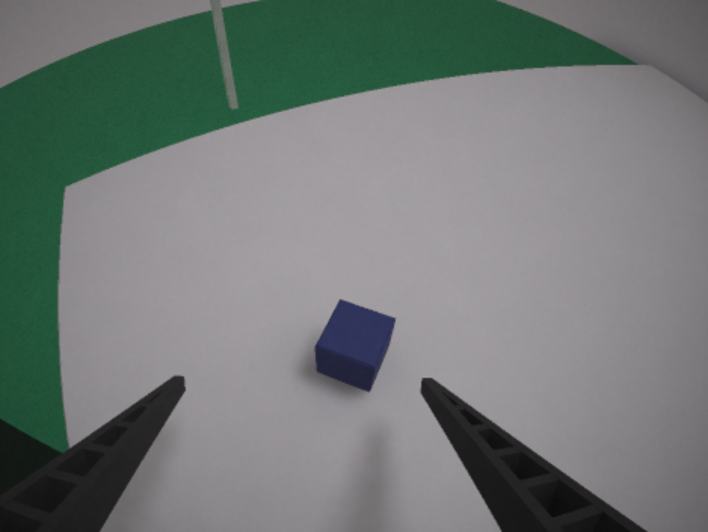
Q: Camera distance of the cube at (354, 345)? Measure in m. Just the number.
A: 0.16
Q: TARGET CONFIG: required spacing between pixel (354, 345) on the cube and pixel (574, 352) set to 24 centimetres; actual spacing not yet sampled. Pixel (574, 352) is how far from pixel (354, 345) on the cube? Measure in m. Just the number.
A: 0.129
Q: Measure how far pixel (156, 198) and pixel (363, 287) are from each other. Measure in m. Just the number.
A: 0.173
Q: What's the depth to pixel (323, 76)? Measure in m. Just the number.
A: 1.926
